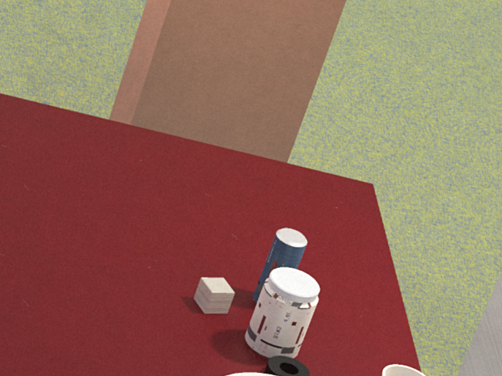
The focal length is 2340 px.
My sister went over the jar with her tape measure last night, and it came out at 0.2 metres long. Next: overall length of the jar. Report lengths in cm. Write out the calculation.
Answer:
Physical span: about 20.0 cm (given)
Answer: 20.0 cm
